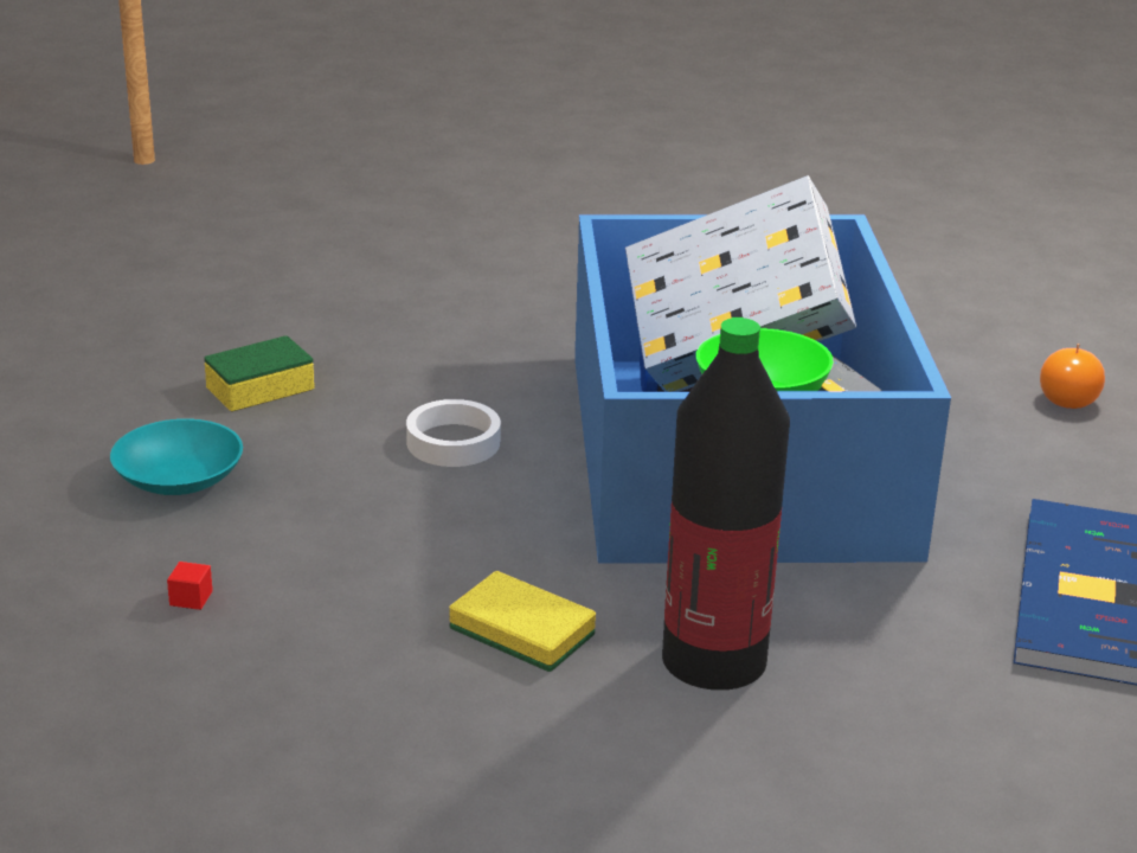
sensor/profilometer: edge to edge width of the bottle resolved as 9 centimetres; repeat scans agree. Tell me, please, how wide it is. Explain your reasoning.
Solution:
True span = 9.0 cm (your figure)
So the width is 9.0 cm.
